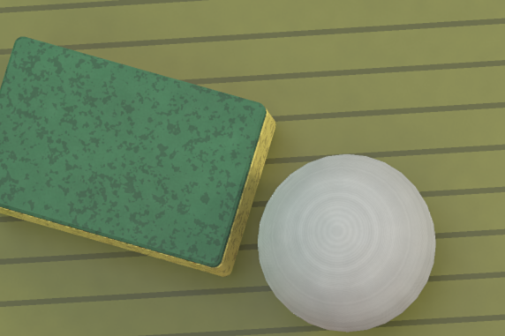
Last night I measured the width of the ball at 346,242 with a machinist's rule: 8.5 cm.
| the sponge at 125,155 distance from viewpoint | 152.2 cm |
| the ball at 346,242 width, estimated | 8.5 cm |
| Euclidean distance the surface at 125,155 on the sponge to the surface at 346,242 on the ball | 13.1 cm |
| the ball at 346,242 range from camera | 147.1 cm |
